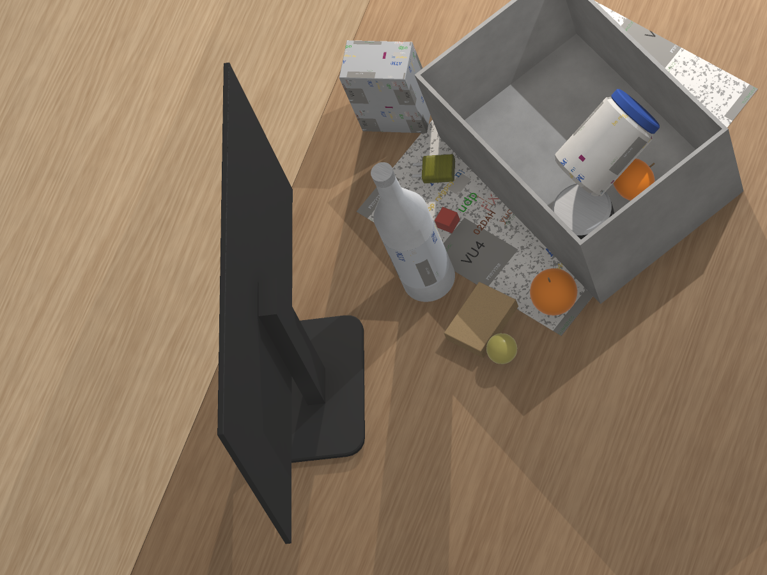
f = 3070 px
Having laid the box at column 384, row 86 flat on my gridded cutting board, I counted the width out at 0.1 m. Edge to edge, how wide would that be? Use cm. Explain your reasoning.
True size = 10.0 cm (from the question)
Answer: 10.0 cm
